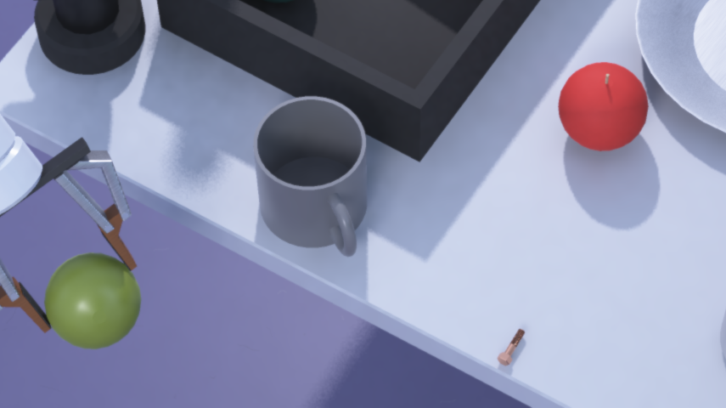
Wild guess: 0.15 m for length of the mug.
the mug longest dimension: 0.12 m
